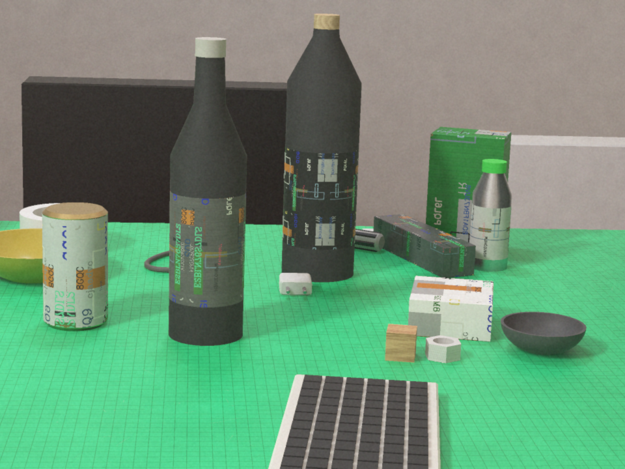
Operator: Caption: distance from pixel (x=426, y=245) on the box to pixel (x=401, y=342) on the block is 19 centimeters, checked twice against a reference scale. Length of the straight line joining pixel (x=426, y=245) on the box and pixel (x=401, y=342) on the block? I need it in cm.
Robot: 19 centimetres
